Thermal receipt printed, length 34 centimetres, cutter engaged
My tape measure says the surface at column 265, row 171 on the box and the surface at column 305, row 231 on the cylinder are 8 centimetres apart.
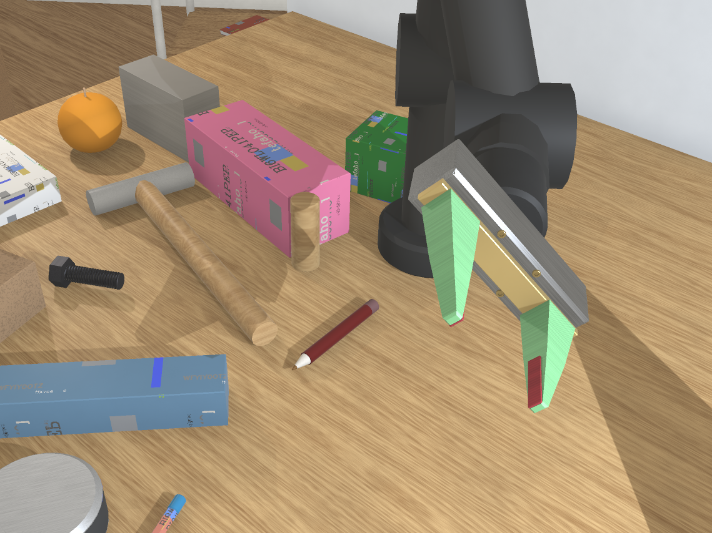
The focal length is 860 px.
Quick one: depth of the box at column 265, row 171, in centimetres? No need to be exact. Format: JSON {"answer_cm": 81}
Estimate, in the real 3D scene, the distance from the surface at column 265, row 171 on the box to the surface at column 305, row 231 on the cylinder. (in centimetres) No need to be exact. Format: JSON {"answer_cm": 8}
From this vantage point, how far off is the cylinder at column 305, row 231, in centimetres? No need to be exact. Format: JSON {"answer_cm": 78}
